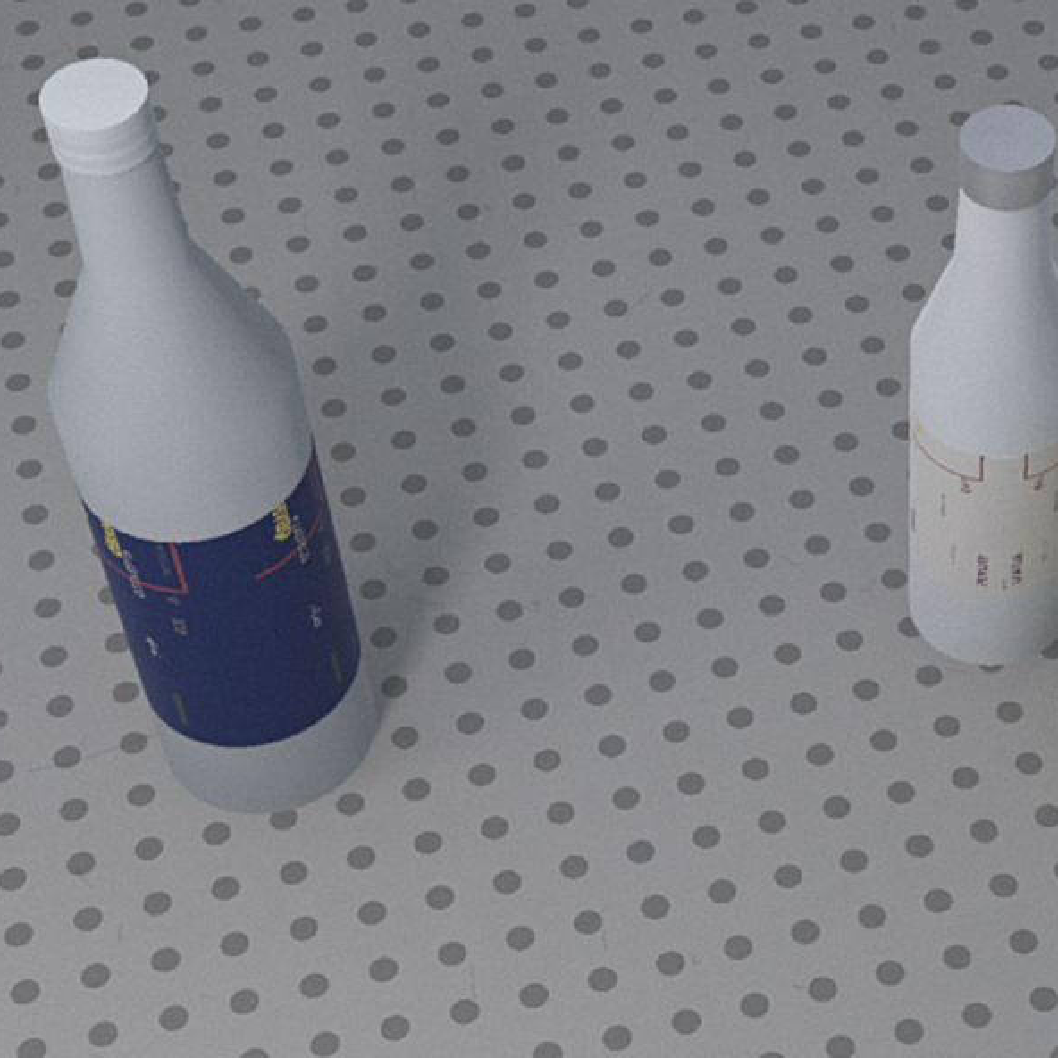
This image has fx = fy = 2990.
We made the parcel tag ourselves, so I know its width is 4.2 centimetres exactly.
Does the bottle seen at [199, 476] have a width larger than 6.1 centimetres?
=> yes
